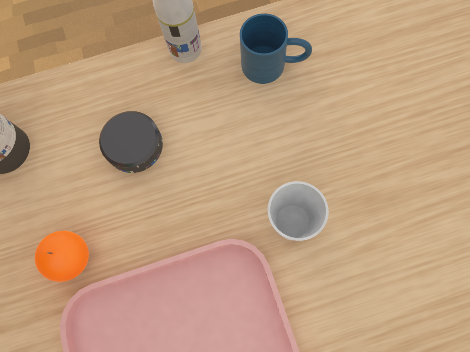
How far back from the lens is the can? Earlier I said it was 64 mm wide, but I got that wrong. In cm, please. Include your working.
Actual span ≈ 8.8 cm
Endpoints: (109, 119), (153, 163)
Span in pixels = √((153 − 109)² + (163 − 119)²) = 62 px
Focal length ≈ 430 px
Distance from the camera = focal length × actual span ÷ span in pixels = 430 × 8.8 ÷ 62 = 61.0 cm
